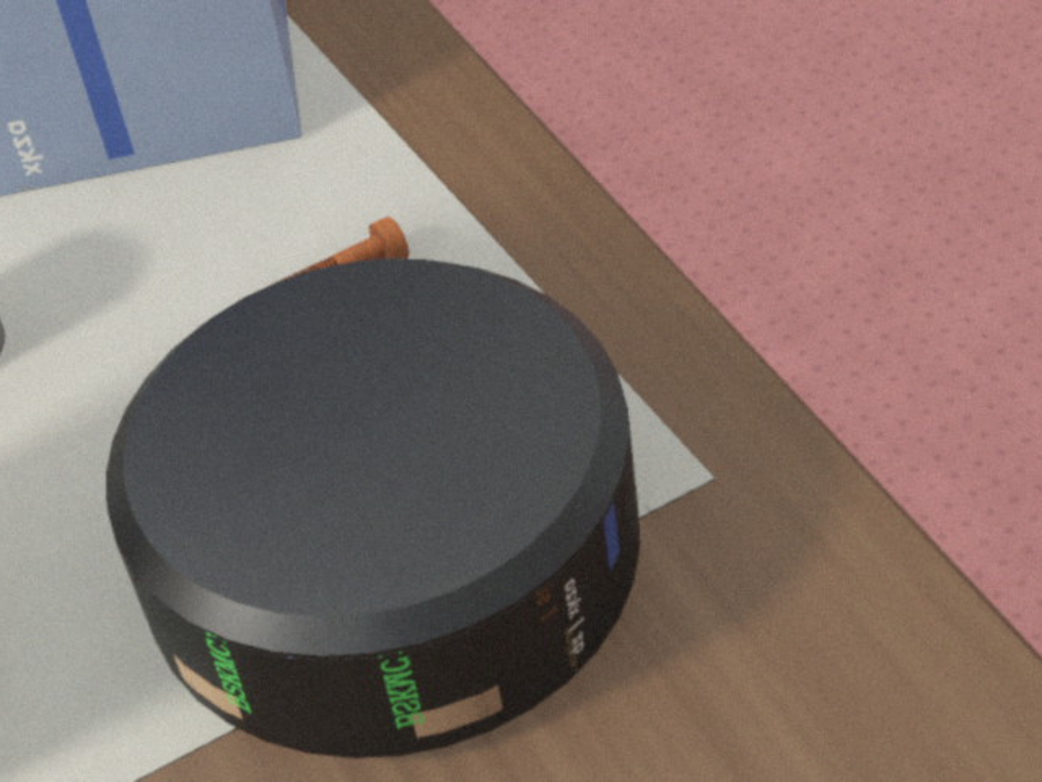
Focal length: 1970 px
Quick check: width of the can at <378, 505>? Just about 8.1 centimetres.
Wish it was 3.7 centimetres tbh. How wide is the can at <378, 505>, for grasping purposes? Around 8.1 centimetres across.
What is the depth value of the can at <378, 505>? It's 30.1 centimetres away.
